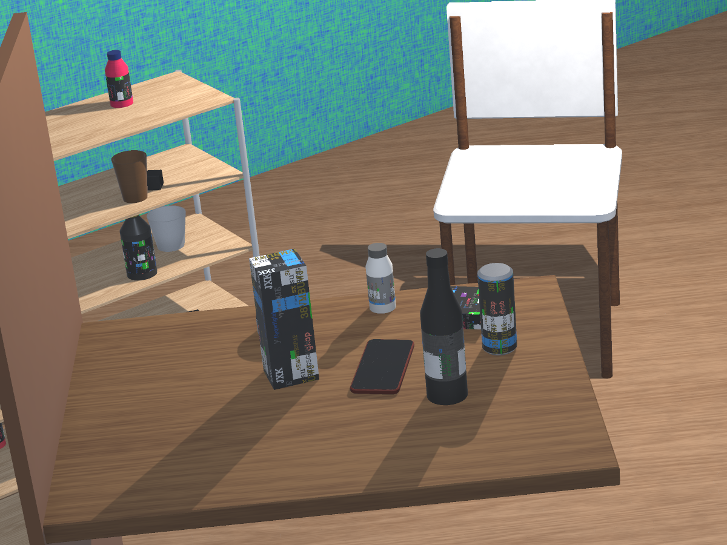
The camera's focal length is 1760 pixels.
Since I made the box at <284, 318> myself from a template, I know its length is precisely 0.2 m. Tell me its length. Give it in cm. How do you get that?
Actual size: about 20.0 cm, as given
There's nothing to calculate: the length is 20.0 cm.
